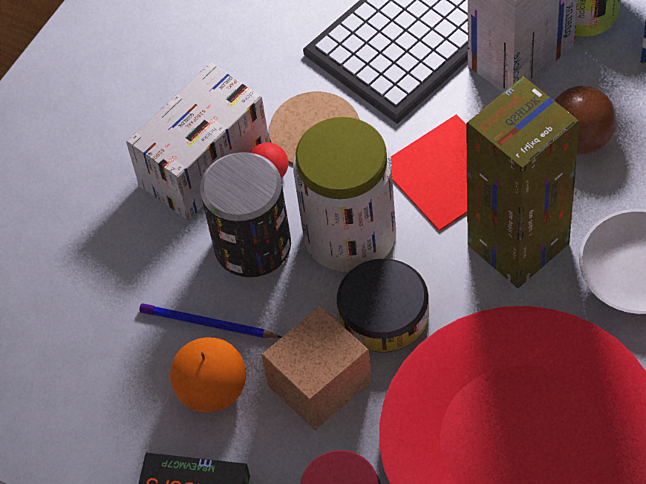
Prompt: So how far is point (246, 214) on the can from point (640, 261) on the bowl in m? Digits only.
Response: 0.38

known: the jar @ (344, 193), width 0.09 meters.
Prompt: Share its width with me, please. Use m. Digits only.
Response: 0.09

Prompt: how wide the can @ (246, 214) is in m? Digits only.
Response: 0.07

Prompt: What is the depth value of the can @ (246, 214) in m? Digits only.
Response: 1.72

